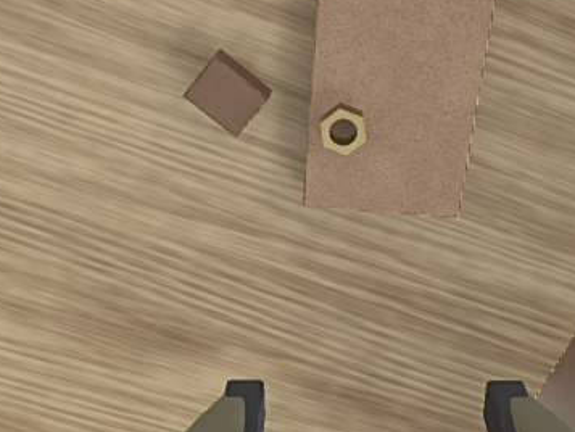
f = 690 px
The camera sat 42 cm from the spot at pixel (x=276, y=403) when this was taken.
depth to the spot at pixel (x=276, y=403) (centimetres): 42
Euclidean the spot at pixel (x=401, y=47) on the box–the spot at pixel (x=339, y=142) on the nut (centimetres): 5
